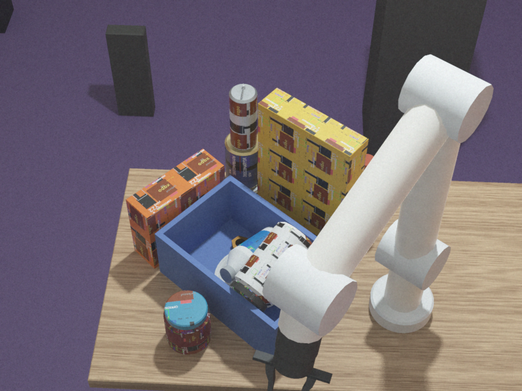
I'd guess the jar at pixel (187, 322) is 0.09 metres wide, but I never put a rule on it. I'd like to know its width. Roughly 0.08 metres.
